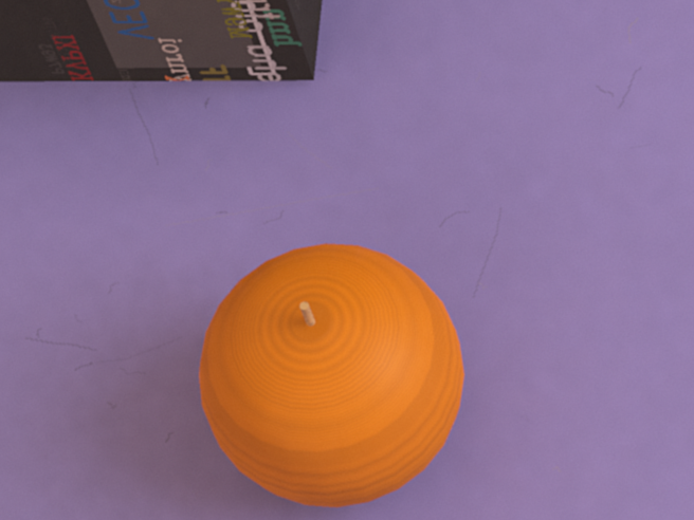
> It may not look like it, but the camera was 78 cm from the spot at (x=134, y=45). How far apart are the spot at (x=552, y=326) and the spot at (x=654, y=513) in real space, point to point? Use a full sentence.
In the real scene, the spot at (x=552, y=326) and the spot at (x=654, y=513) are separated by 5.4 cm, point to point.
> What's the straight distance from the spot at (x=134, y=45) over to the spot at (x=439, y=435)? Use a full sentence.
A straight line from the spot at (x=134, y=45) to the spot at (x=439, y=435) would be 13.8 cm long.
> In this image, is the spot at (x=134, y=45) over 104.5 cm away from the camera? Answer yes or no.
No.
